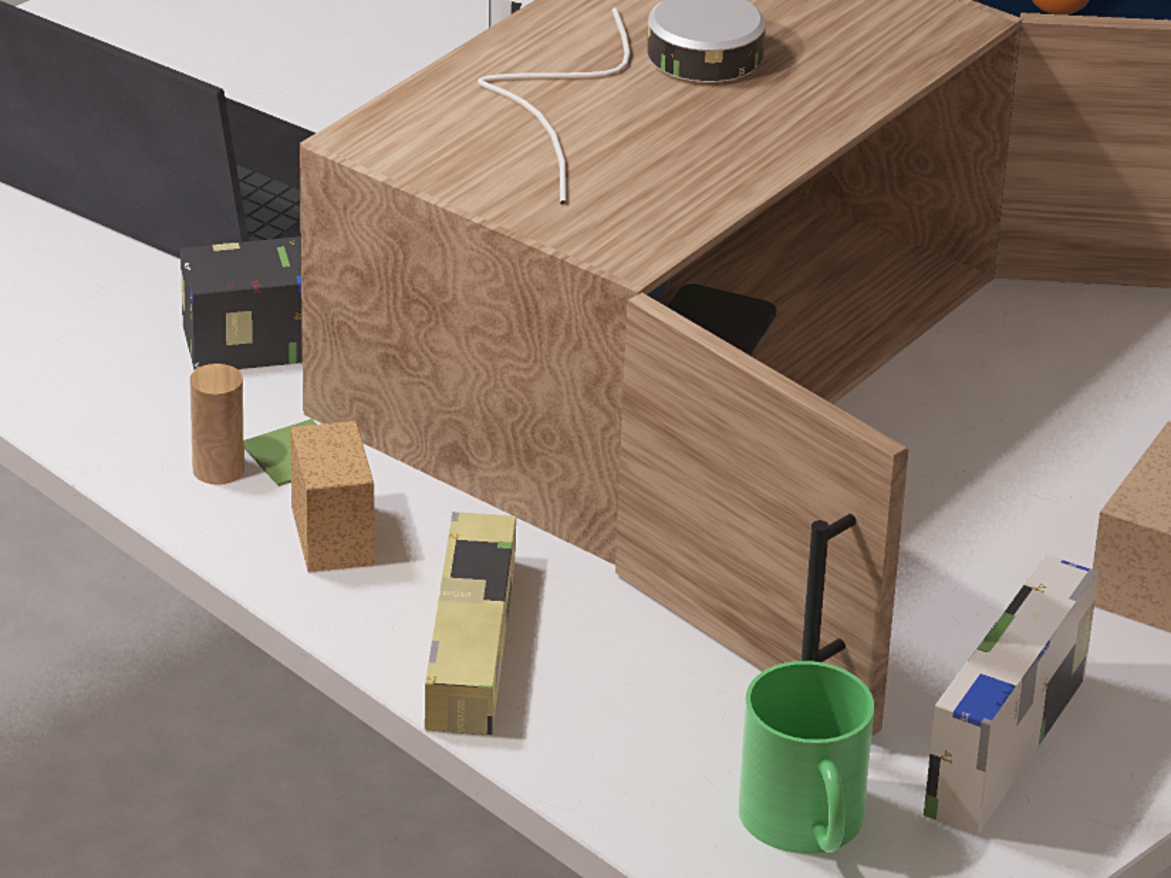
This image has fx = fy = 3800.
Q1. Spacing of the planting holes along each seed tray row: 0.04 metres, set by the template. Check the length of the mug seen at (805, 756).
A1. 0.12 metres

